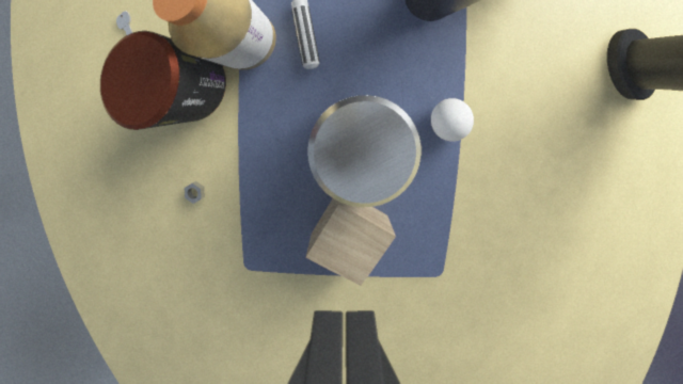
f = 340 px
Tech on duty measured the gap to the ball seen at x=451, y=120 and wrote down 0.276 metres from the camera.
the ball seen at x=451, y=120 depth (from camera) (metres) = 0.276
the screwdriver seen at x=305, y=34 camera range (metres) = 0.279
